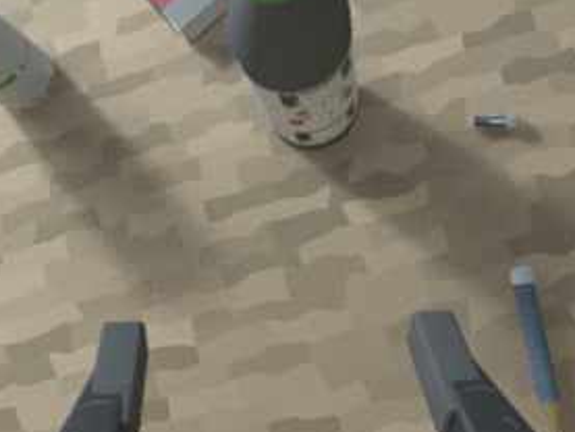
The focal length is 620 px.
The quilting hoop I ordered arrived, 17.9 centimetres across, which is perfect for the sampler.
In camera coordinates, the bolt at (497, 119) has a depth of 40.7 centimetres.
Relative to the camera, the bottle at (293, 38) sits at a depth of 28.4 centimetres.
